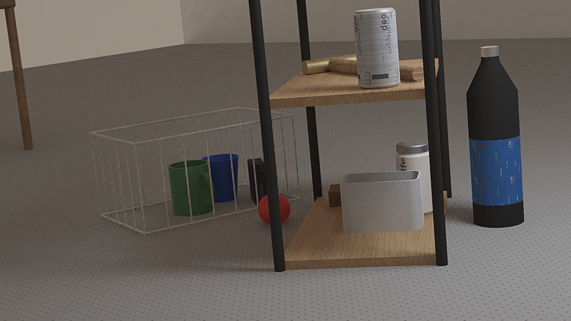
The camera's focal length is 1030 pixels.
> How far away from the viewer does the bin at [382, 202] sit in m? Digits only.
1.76
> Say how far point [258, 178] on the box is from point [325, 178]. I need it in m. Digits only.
0.25
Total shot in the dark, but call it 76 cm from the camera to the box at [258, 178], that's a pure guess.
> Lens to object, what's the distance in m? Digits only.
2.13
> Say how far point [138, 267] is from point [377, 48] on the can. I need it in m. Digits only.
0.55
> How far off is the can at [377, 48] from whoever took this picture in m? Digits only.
1.59
